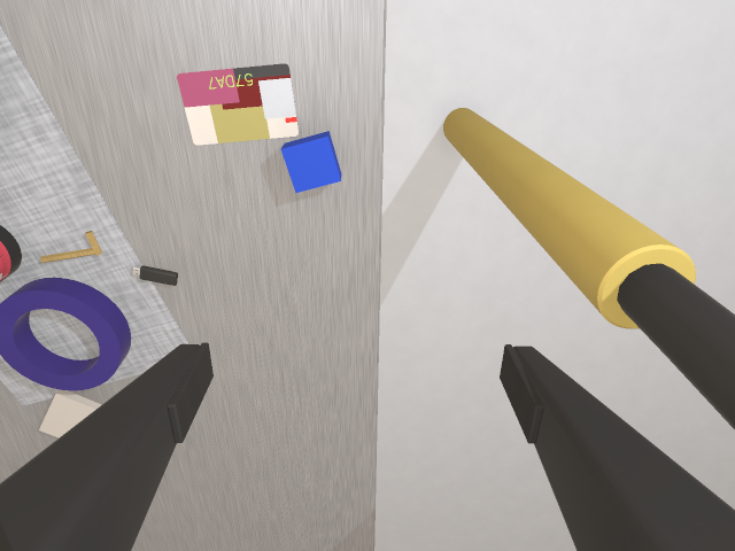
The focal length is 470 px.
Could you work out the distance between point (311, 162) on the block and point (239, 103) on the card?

Roughly 7.3 cm.

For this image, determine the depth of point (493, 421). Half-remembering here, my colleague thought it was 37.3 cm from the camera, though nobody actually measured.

Around 164.8 cm.

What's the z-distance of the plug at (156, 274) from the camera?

The depth is 42.6 cm.

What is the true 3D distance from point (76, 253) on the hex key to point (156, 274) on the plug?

Close to 7 cm.

